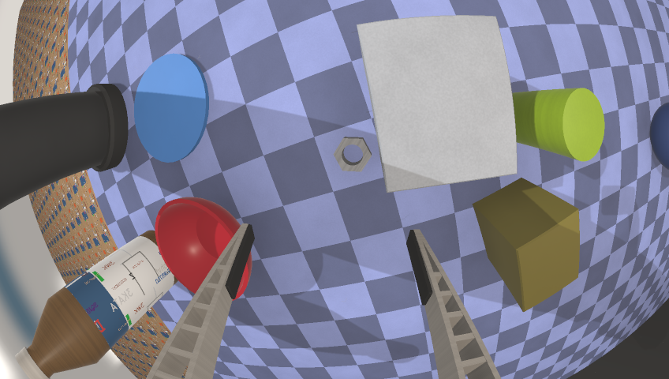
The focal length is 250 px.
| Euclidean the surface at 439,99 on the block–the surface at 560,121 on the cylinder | 5.3cm. |
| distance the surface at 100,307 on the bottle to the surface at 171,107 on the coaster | 16.2cm. |
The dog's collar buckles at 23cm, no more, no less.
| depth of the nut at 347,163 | 14.5cm. |
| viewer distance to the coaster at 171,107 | 15.6cm. |
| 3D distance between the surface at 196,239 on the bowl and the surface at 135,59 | 17.5cm. |
